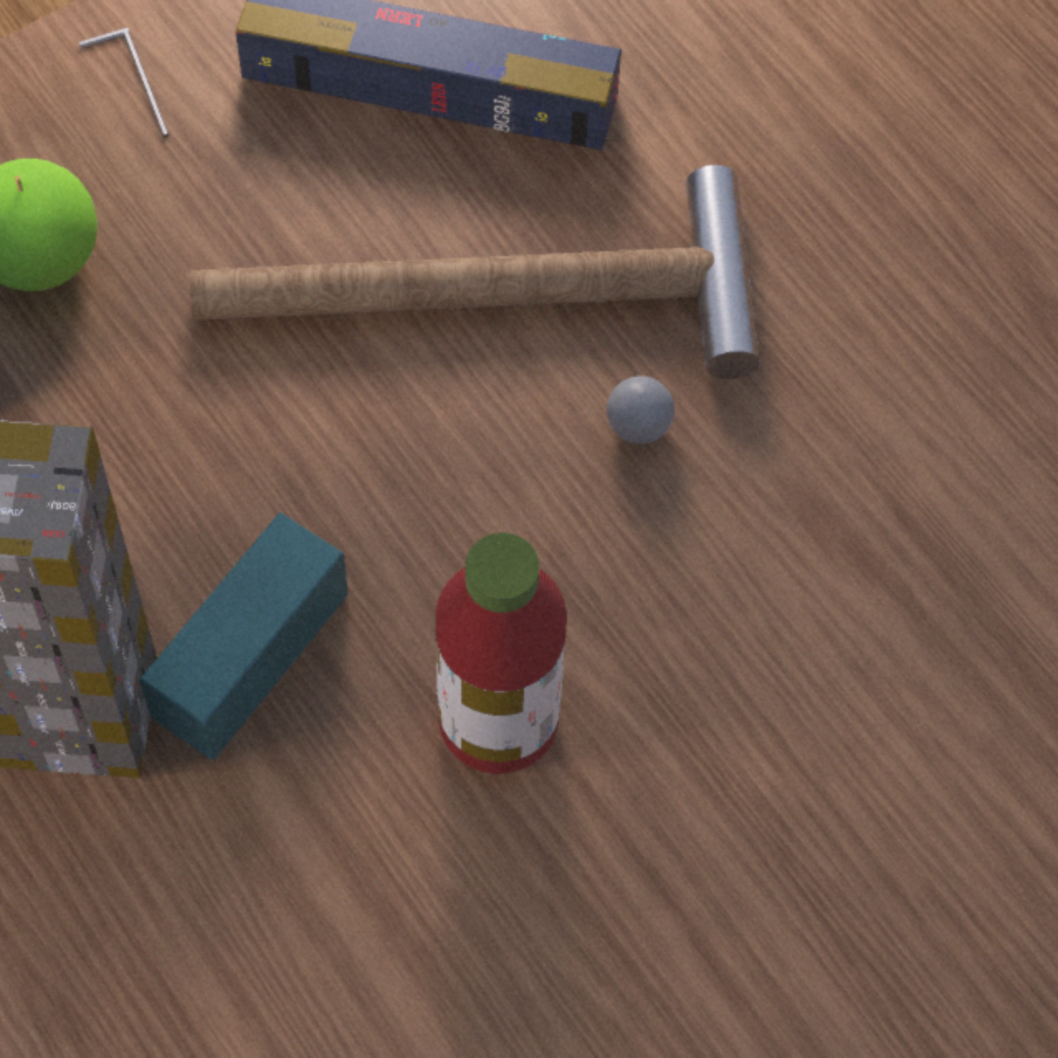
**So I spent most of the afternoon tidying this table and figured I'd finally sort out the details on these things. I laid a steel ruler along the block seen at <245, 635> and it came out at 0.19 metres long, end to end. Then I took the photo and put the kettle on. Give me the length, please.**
0.19 metres

